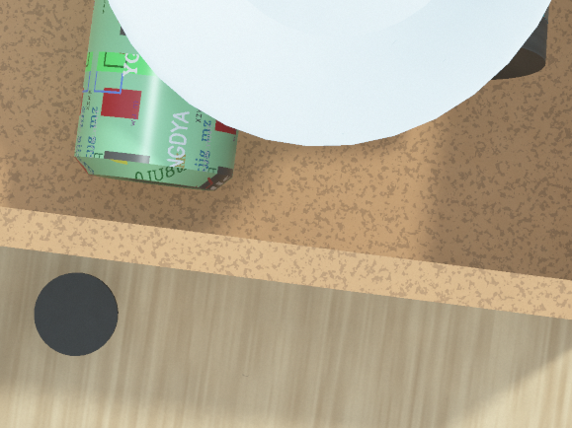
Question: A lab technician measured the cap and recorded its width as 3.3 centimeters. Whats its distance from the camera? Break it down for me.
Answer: Real span = 3.3 cm (as stated)
Endpoints: (34, 314), (118, 314)
Span in pixels = 118 - 34 = 84 px
Focal length ≈ 2880 px
Distance from the camera = focal length × real span / span in pixels = 2880 × 3.3 / 84 = 113.1 cm
